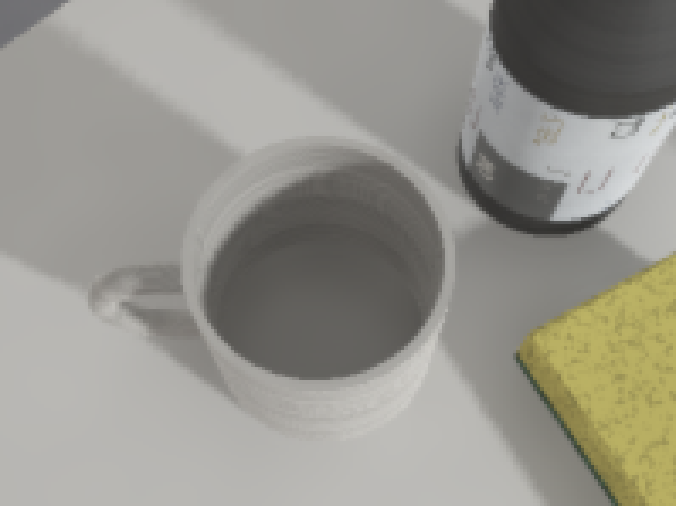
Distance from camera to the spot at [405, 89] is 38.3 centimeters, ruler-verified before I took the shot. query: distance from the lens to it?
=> The camera is 38.3 centimeters from the spot at [405, 89].
